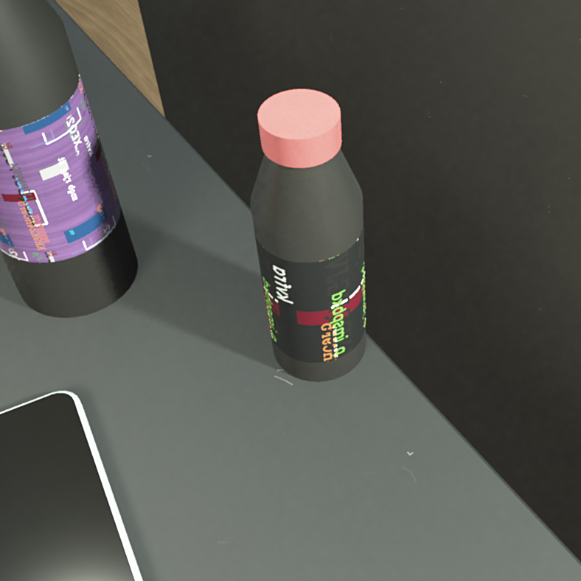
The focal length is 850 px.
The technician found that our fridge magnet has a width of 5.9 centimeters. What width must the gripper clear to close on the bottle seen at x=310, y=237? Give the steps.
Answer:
Depth: about 33.9 cm
Endpoints: (255, 237), (363, 233)
Apparent size = sqrt((363 - 255)^2 + (237 - 233)^2) = 108 px
Actual size = depth * apparent size / focal length = 33.9 * 108 / 850 = 4.3 cm
